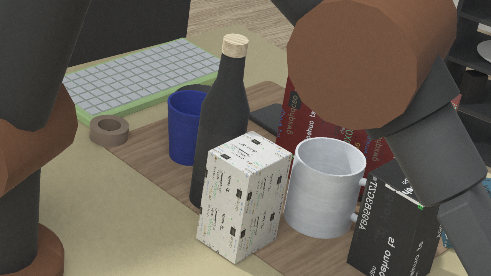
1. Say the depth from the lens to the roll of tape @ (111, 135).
It's 133.8 cm away.
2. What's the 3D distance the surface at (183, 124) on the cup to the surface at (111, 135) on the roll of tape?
My estimate is 11.2 cm.
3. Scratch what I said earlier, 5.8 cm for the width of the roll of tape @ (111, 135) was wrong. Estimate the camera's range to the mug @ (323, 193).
Its depth is about 120 cm.
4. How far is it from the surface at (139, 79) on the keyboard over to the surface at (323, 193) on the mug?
I'd say 41.8 cm.
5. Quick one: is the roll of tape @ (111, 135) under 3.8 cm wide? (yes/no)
no
